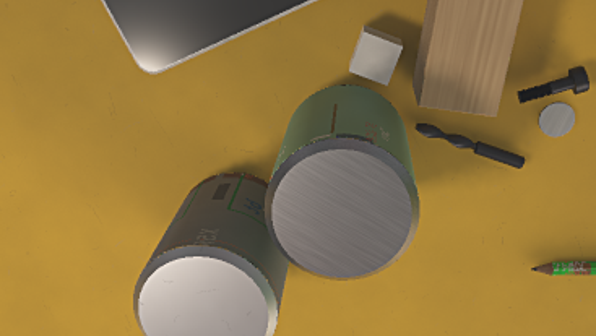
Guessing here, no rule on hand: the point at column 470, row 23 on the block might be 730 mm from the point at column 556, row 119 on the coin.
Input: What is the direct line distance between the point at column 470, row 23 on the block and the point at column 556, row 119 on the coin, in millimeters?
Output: 100 mm
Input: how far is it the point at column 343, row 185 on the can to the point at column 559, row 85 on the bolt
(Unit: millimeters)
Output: 158 mm
